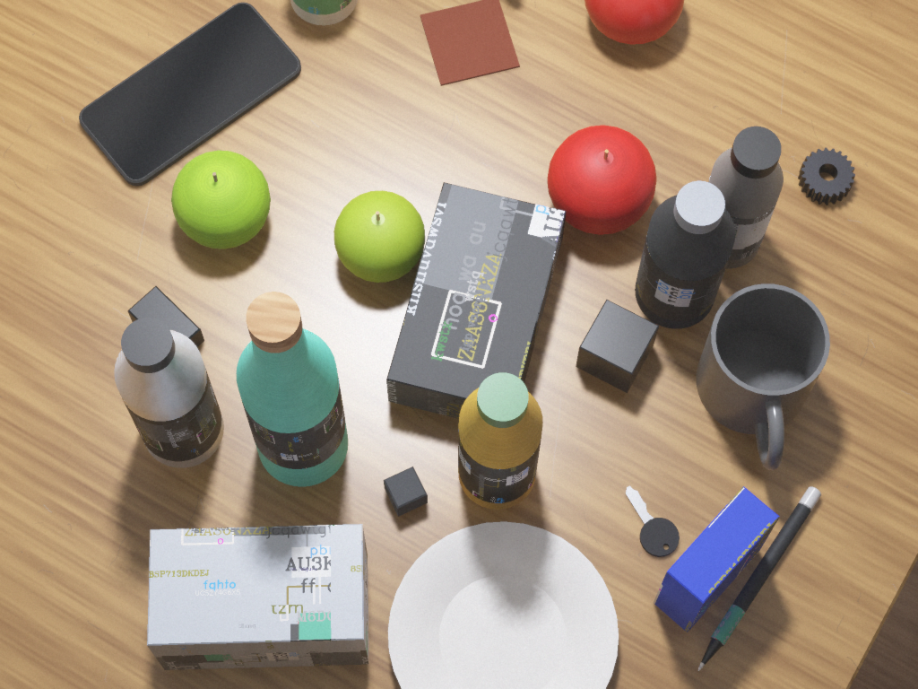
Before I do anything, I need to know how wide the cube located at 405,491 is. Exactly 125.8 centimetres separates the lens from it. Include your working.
Distance = 125.8 cm (from the question)
Edges: (390, 498), (422, 483)
Size in pixels = √((422 − 390)² + (498 − 483)²) = 35 px
Focal length ≈ 1960 px
Physical size = distance × size in pixels ÷ focal length = 125.8 × 35 ÷ 1960 = 2.2 cm
